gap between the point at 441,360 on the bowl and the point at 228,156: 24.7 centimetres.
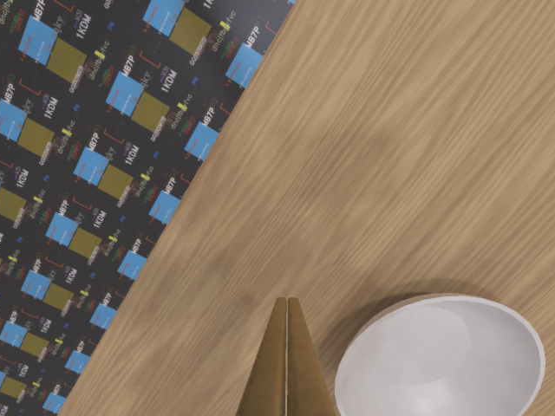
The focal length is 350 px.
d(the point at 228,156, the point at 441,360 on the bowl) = 24.7 centimetres.
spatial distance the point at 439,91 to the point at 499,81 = 3.8 centimetres.
